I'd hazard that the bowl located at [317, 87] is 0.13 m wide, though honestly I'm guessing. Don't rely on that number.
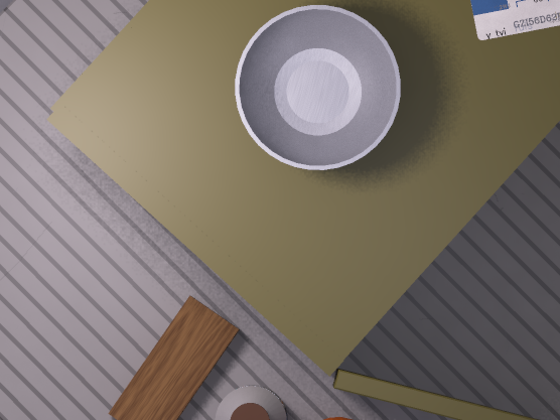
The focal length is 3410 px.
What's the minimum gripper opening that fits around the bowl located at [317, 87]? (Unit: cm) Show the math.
Depth ≈ 242.6 cm
Edges: (259, 29), (375, 145)
Size in the image = √((375 - 259)² + (145 - 29)²) = 164 px
Actual size = depth × size in the image / focal length = 242.6 × 164 / 3410 = 11.7 cm
